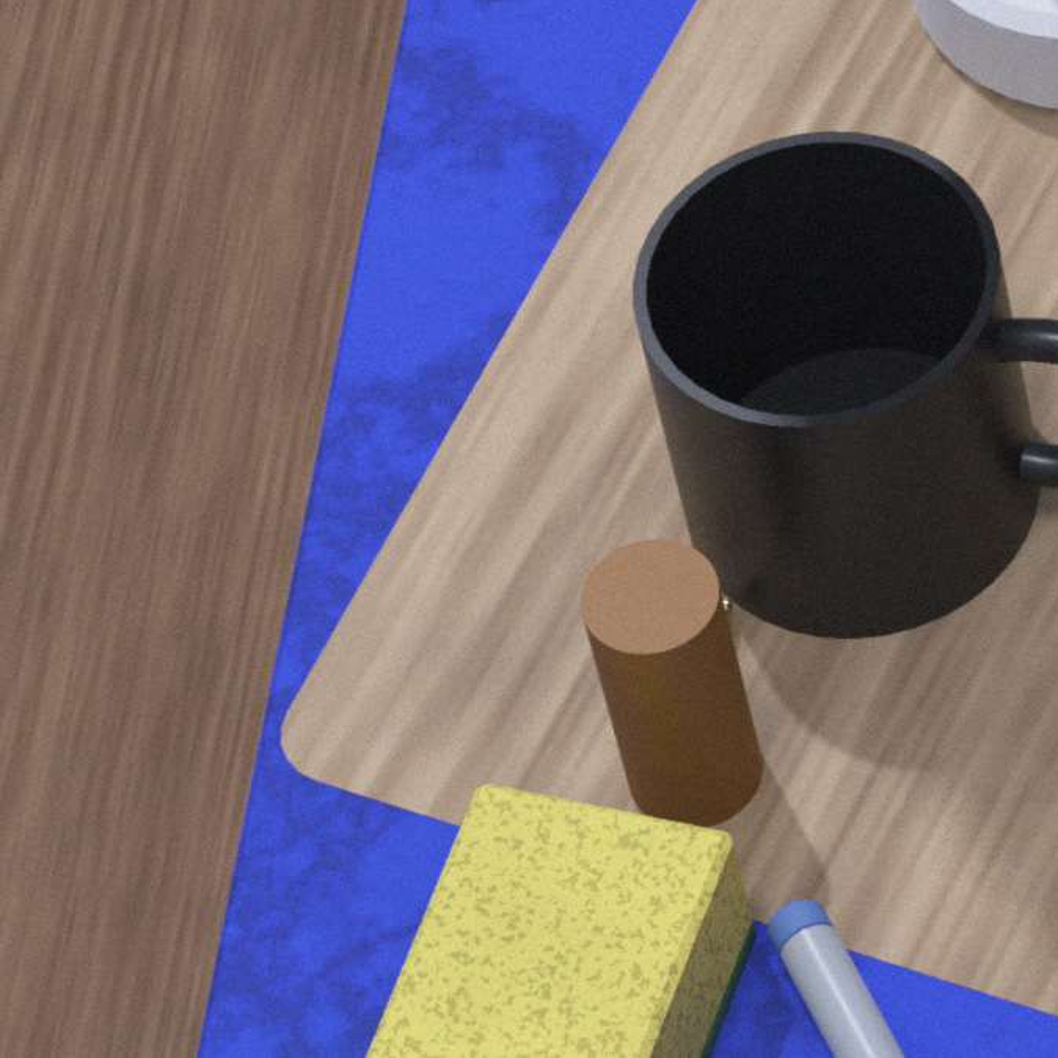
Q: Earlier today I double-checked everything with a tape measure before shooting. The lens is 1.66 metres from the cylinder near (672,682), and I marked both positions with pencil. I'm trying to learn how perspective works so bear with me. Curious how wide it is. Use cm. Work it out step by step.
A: Distance ≈ 166.0 cm (your figure)
Edges: (606, 700), (739, 667)
Size in the image = √((739 − 606)² + (700 − 667)²) = 137 px
Focal length ≈ 7900 px
Physical size = distance × size in the image ÷ focal length = 166.0 × 137 ÷ 7900 = 2.9 cm
